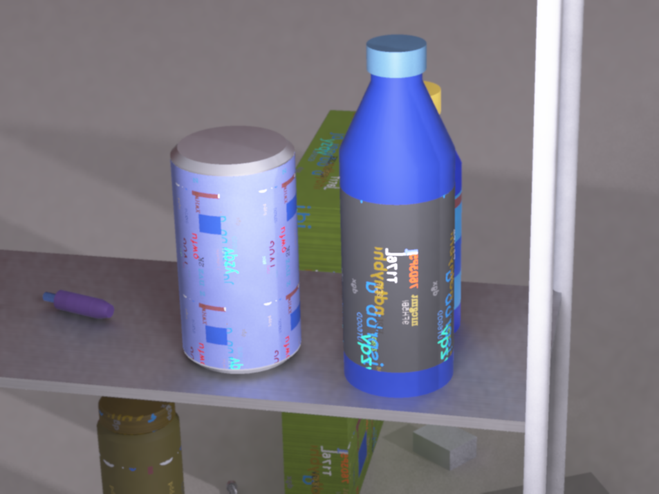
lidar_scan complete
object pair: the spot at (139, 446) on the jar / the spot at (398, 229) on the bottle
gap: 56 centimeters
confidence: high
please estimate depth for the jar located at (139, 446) 153 centimeters.
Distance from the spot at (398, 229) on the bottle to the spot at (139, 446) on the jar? No need to estimate: it's 56 centimeters.
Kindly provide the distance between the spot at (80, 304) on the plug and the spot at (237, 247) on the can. I get 18 centimeters.
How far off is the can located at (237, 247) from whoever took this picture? 109.4 centimeters from the camera.
